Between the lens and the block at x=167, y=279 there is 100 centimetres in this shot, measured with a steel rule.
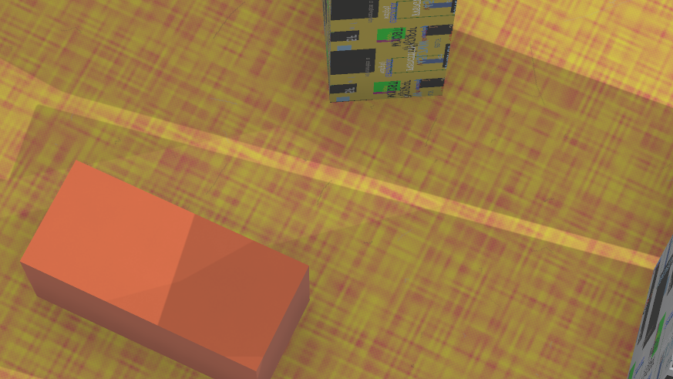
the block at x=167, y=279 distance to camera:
100 centimetres
